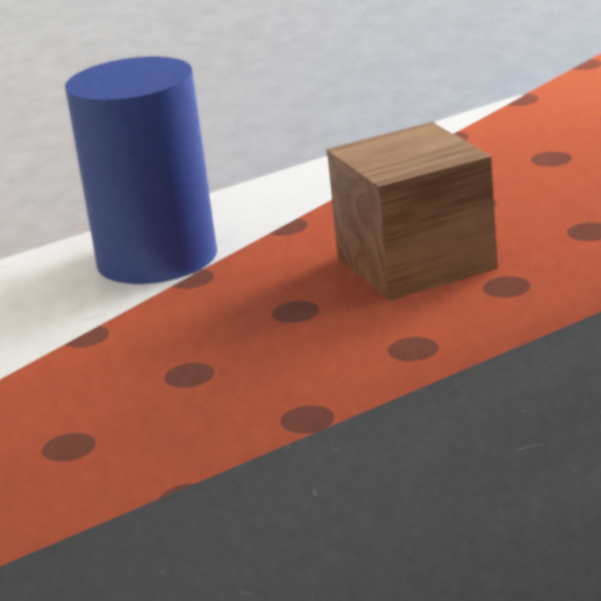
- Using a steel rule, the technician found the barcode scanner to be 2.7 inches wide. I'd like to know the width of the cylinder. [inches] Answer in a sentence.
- In reality, the cylinder is 1.8 inches wide.
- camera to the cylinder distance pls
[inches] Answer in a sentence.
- The distance between the lens and the cylinder is 22.5 inches.
